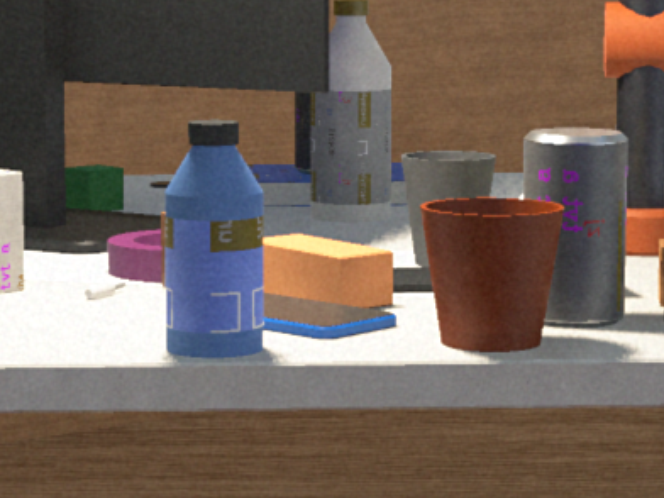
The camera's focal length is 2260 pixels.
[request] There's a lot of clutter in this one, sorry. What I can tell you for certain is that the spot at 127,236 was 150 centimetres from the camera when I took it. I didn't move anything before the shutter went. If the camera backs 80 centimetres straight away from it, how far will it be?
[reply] 230 centimetres
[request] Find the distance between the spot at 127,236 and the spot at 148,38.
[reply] 17 centimetres
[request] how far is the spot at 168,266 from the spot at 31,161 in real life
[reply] 45 centimetres
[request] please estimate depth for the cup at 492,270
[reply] 120 centimetres
